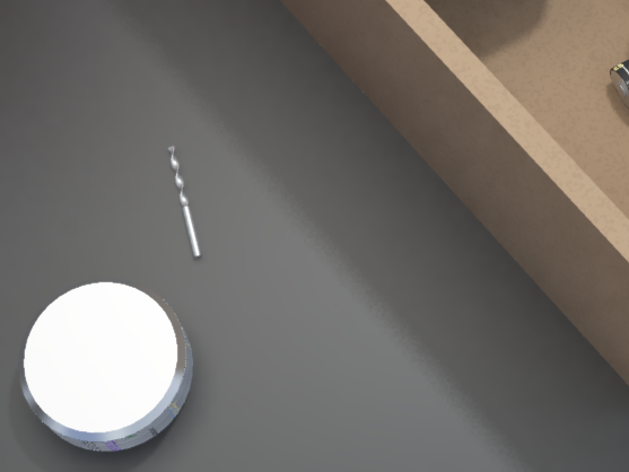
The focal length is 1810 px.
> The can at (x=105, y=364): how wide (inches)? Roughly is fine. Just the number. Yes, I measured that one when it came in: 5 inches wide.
5
